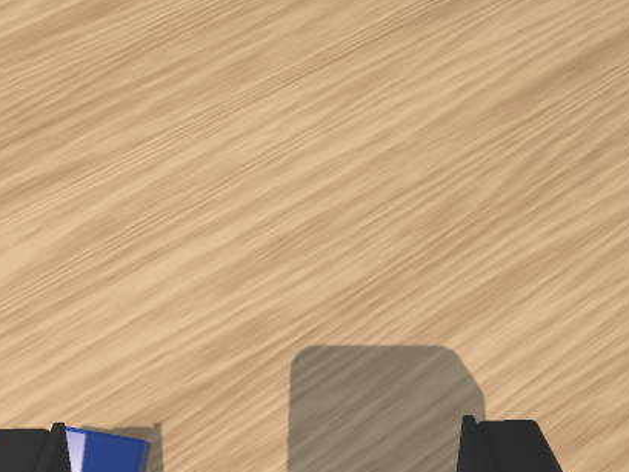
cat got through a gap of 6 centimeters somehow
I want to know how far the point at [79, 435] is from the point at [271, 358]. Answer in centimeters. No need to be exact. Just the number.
5
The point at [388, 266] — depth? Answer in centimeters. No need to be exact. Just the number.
20
